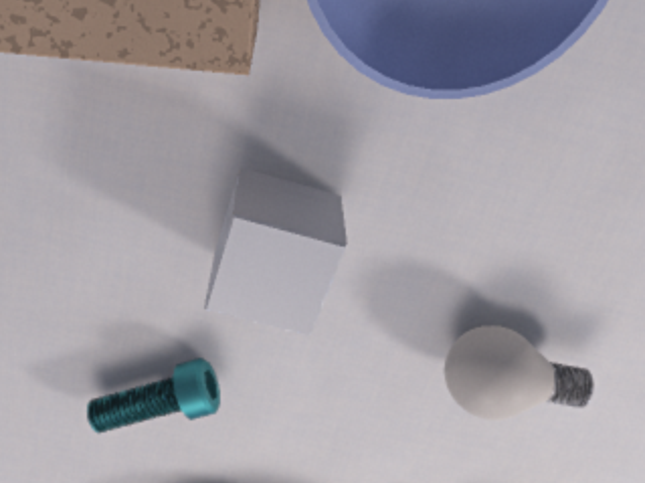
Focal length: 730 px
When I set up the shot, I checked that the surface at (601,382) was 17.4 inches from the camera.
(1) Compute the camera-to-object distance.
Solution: 17.4 inches
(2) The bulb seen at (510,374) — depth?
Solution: 14.9 inches
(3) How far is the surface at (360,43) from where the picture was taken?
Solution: 12.4 inches
